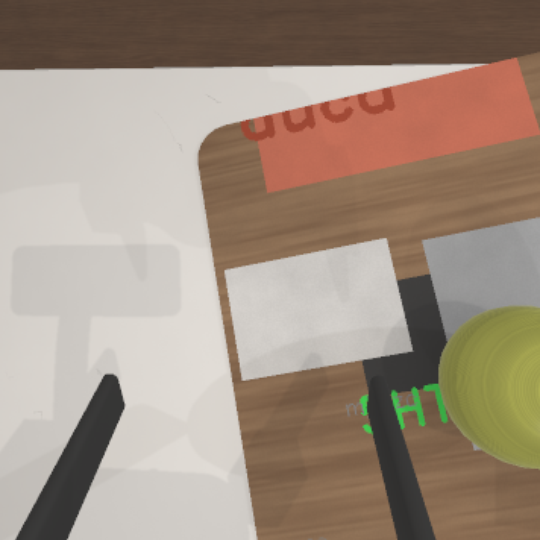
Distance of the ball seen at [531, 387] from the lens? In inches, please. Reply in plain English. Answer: Depth: 4.9 inches.
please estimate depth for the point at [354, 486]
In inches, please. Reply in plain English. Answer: About 6.9 inches.
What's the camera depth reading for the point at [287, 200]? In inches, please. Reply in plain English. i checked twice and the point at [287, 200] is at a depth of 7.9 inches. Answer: 7.9 inches.
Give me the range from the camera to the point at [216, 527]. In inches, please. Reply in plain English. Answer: That's 7.2 inches.
